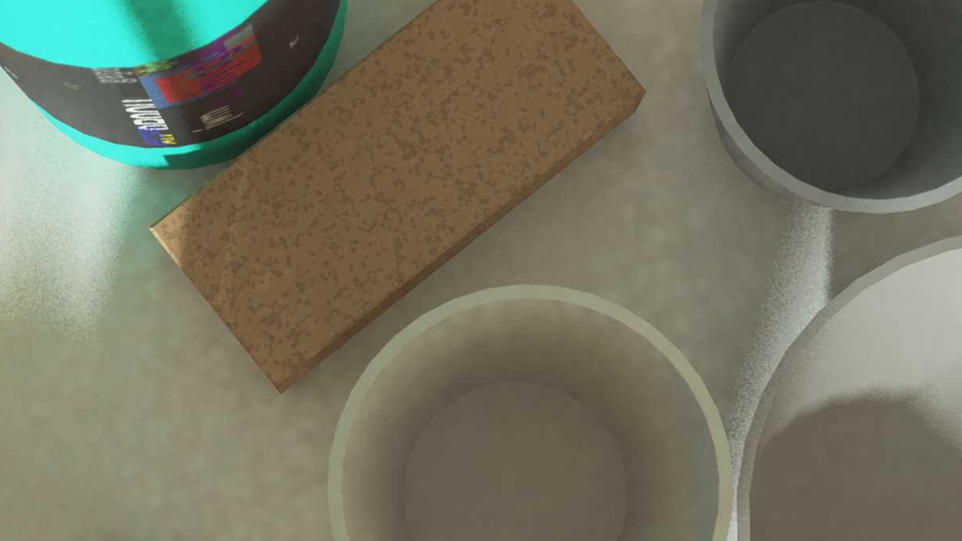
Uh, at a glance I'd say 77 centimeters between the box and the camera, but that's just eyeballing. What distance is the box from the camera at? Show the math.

Real size ~ 11.3 cm
Edge pixels: (214, 311), (584, 16)
Apparent size = sqrt((584 - 214)**2 + (311 - 16)**2) = 473 px
Focal length ~ 2880 px
Distance = focal length * real size / apparent size = 2880 * 11.3 / 473 = 68.8 cm
